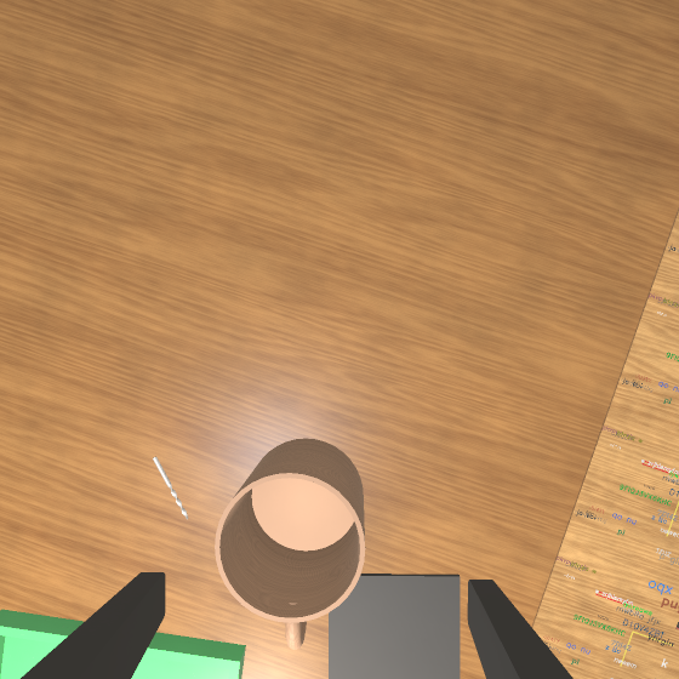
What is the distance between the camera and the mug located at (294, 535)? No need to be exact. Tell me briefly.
45 cm, roughly.
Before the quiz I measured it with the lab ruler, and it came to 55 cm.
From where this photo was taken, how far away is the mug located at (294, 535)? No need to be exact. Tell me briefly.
55 cm, as you mentioned.
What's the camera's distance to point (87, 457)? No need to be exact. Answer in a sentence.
The depth is 56 cm.
